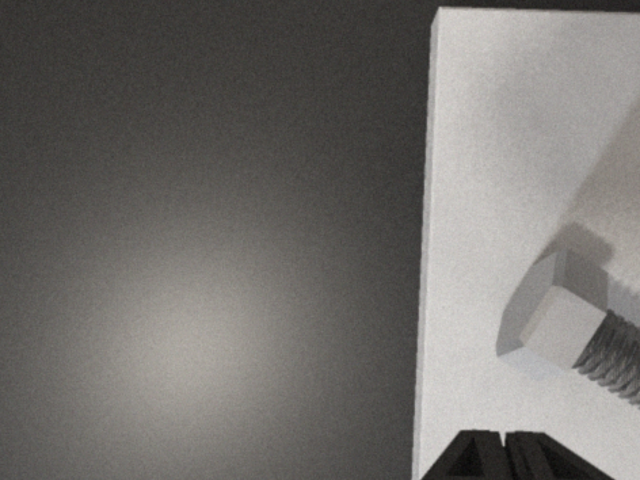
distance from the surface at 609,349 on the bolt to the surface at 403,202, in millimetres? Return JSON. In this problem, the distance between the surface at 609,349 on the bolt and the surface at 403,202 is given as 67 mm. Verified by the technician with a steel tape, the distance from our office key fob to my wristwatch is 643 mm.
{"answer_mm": 67}
